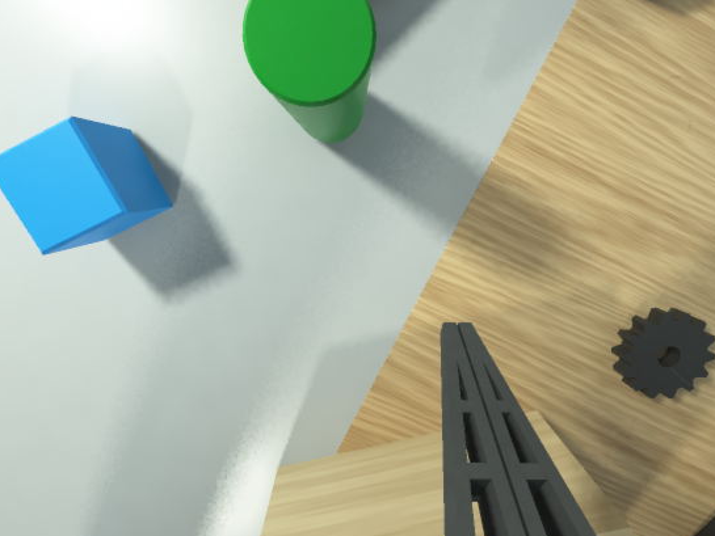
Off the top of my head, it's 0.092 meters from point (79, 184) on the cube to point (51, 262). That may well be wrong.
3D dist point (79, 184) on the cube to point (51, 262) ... 0.071 meters
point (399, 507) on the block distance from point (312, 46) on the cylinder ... 0.176 meters
